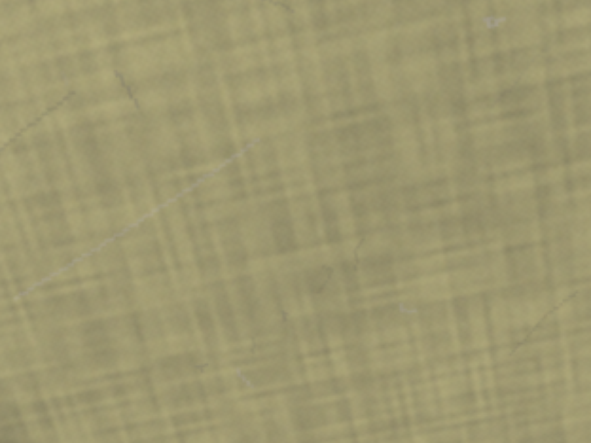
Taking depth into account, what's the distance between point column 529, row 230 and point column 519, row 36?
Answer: 2.5 centimeters
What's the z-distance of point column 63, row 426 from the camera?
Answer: 13.7 centimeters
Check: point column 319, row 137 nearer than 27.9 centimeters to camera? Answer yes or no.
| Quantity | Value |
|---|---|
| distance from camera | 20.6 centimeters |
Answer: yes
